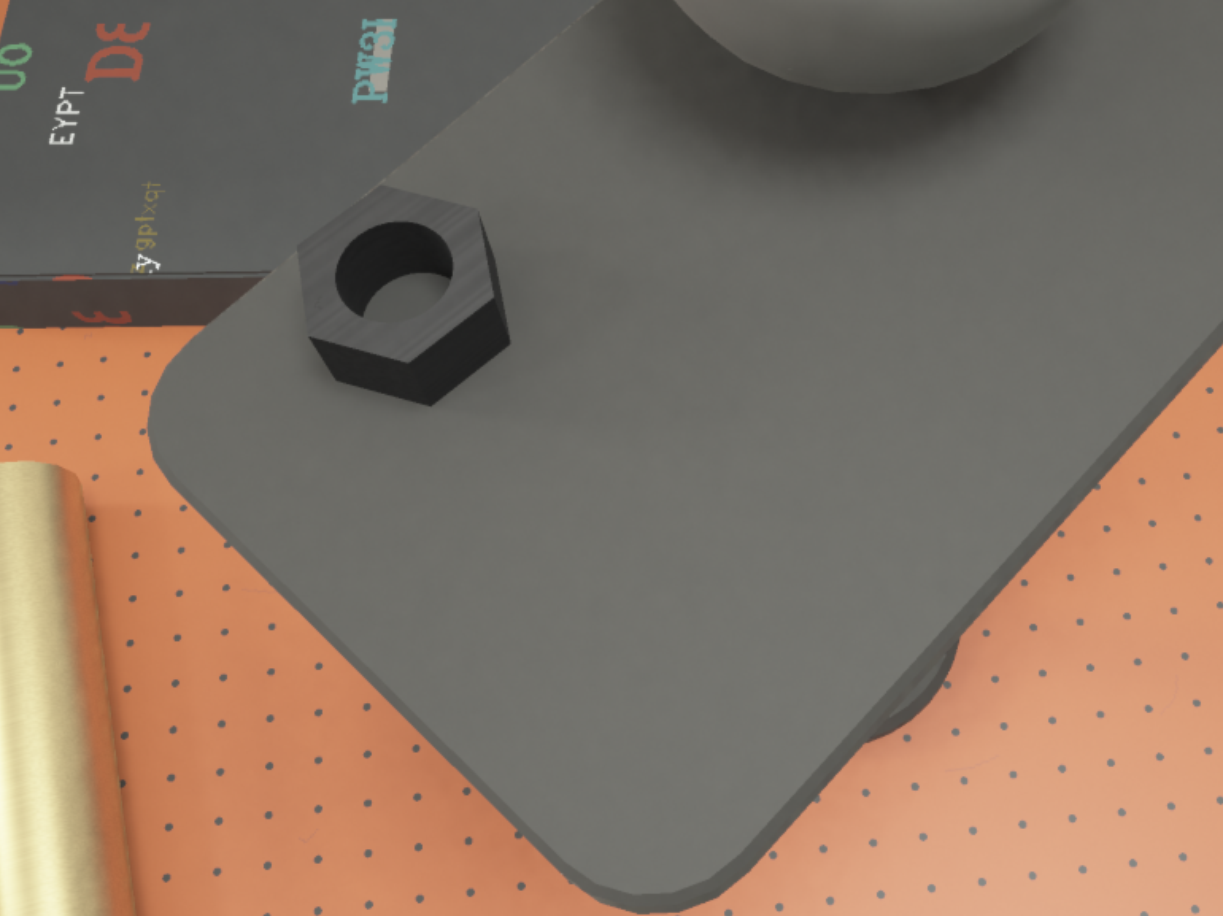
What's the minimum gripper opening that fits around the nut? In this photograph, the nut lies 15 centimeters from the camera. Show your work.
Distance: about 15.0 cm (from the question)
Opposite edges: (321, 357), (486, 236)
Span in the image = sqrt((486 - 321)^2 + (357 - 236)^2) = 205 px
Focal length: about 1410 px
Actual span = distance * span in the image / focal length = 15.0 * 205 / 1410 = 2.2 cm
